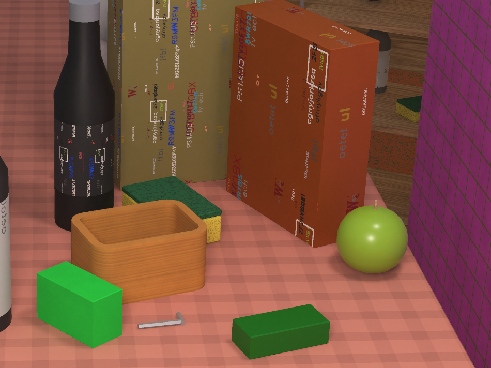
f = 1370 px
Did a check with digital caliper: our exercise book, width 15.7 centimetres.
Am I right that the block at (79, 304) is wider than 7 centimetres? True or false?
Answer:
false
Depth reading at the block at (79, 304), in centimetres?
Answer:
about 116 centimetres
